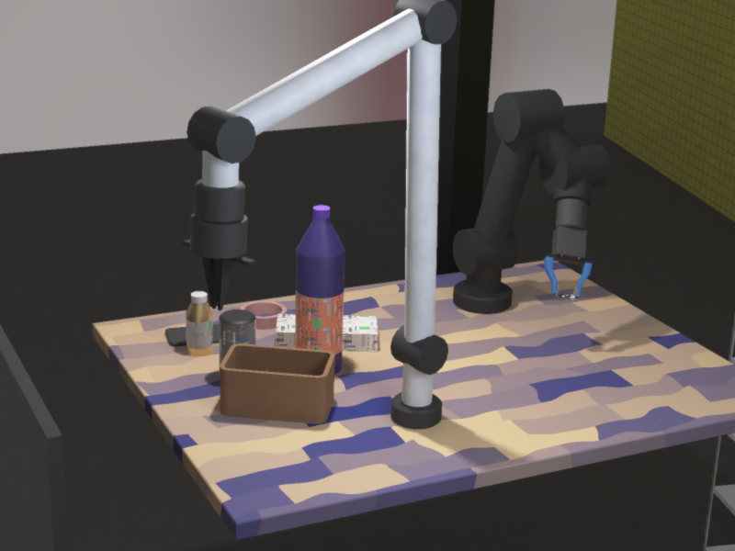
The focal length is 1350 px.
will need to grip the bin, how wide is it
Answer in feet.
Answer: 0.6 ft
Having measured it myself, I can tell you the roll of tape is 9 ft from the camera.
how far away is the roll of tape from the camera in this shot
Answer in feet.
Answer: 9 ft
